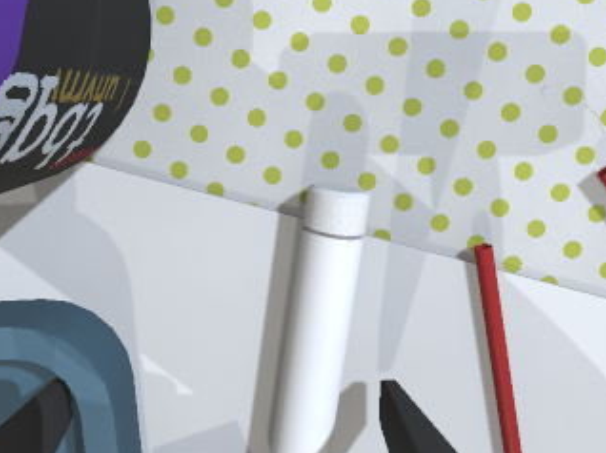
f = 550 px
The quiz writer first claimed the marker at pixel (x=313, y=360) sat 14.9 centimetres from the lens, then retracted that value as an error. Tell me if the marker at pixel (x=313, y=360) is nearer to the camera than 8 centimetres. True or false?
False

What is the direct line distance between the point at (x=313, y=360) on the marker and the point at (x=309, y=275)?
1.9 centimetres

